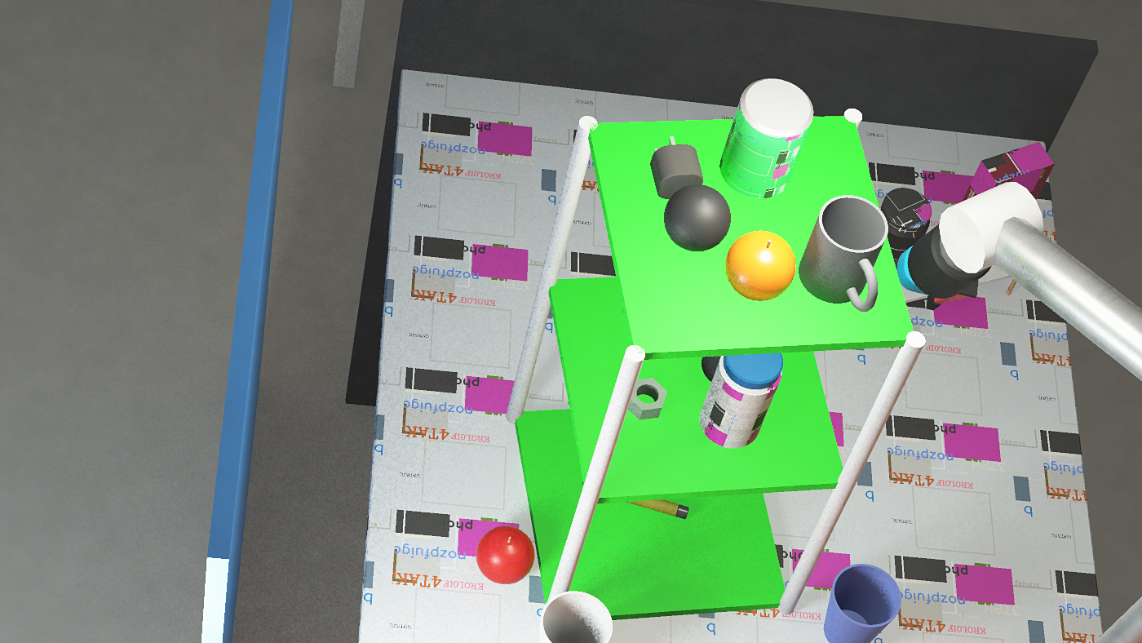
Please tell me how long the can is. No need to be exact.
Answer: approximately 13 cm
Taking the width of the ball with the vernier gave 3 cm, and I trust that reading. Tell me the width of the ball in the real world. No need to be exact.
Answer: 3 cm
